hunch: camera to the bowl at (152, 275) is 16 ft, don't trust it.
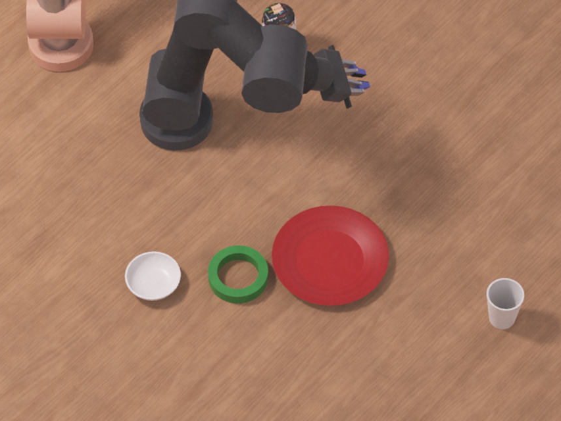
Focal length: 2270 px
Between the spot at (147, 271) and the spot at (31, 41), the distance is 1.8 ft.
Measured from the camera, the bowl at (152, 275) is 13.6 ft away.
